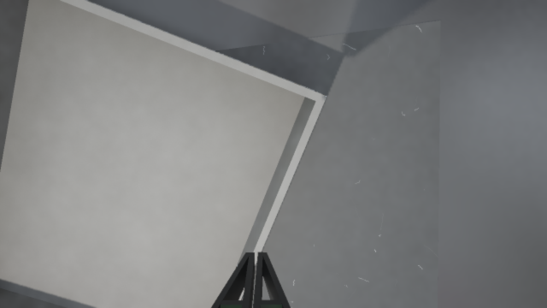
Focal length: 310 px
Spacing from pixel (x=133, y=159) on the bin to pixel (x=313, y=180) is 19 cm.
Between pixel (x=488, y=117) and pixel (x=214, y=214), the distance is 30.5 cm.
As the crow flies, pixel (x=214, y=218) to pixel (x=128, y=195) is 9.5 cm.
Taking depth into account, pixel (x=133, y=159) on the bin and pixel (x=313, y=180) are 19 cm apart.
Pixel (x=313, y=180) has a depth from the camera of 33.6 cm.
